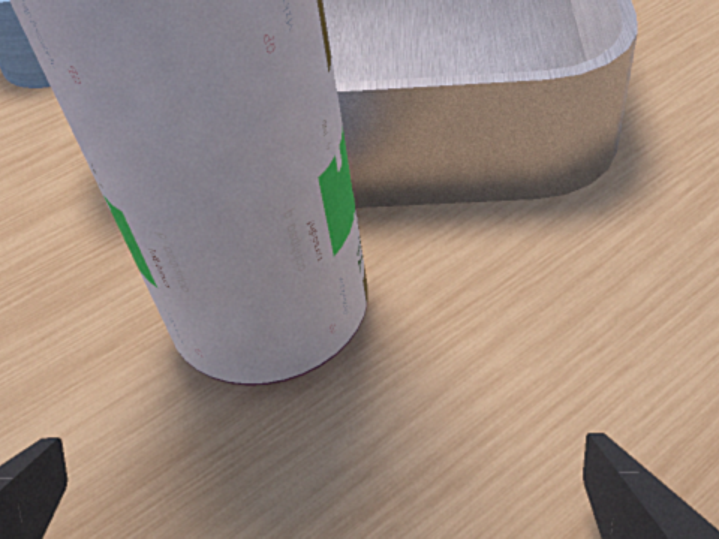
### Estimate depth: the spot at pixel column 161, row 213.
0.15 m

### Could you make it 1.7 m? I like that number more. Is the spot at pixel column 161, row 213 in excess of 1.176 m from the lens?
Nope

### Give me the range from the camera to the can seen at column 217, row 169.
0.141 m

